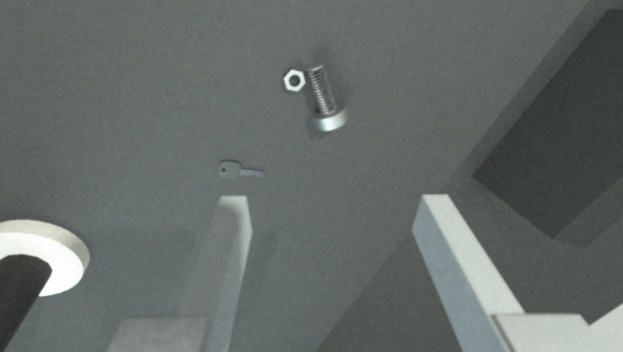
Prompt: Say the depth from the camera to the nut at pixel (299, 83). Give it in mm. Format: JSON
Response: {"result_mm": 243}

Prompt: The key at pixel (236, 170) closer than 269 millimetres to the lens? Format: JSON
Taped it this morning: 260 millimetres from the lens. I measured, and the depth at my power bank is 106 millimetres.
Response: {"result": true}

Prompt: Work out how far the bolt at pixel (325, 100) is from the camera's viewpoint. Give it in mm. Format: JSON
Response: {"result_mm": 225}

